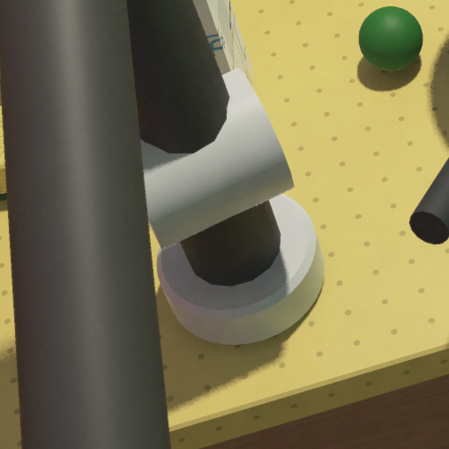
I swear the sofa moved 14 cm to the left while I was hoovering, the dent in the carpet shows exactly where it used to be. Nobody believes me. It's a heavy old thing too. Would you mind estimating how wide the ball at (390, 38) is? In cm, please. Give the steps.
Depth ≈ 103.2 cm
Opposite edges: (368, 61), (413, 16)
Size in pixels = √((413 - 368)² + (61 - 16)²) = 64 px
Focal length ≈ 1580 px
Real size = depth × size in pixels / focal length = 103.2 × 64 / 1580 = 4.2 cm
